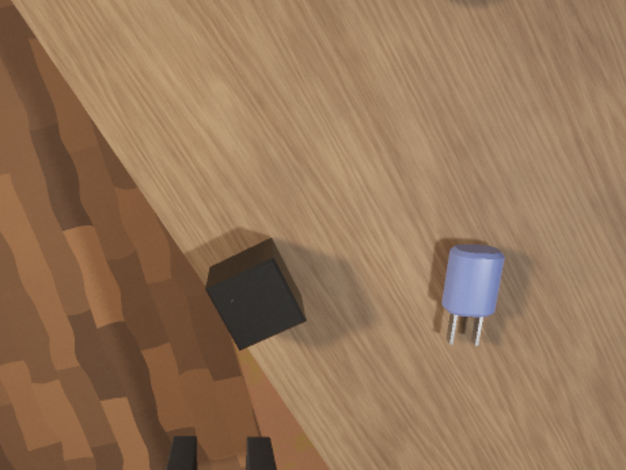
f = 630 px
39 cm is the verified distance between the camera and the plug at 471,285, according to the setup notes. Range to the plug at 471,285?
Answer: 39 cm.
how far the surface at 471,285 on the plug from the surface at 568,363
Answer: About 10.1 cm.
